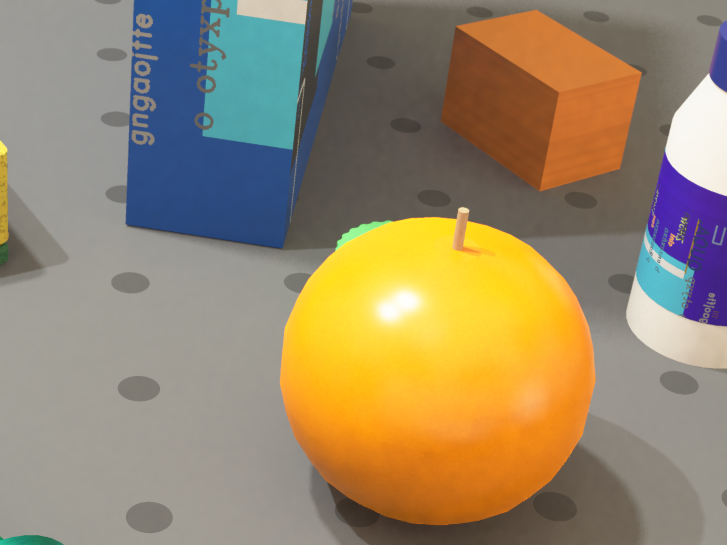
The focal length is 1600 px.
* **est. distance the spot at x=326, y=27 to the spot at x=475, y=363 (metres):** 0.21
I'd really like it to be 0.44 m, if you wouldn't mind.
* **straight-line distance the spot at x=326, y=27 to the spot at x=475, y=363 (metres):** 0.21
